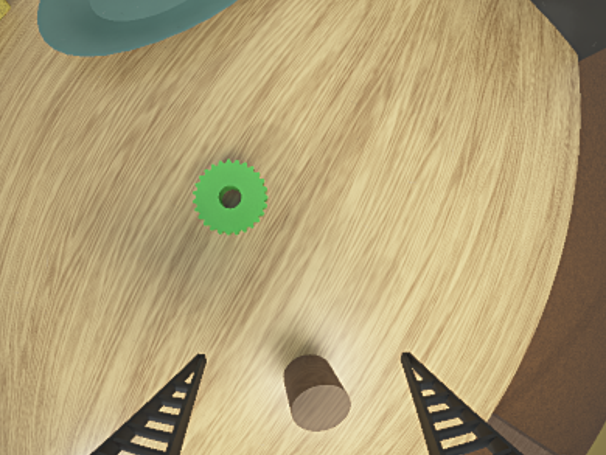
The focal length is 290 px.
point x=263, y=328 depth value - 16 cm.
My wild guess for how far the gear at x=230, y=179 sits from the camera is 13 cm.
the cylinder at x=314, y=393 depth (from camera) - 13 cm.
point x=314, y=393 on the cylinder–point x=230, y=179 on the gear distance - 11 cm.
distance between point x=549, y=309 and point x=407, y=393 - 156 cm.
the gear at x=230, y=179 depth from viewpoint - 14 cm.
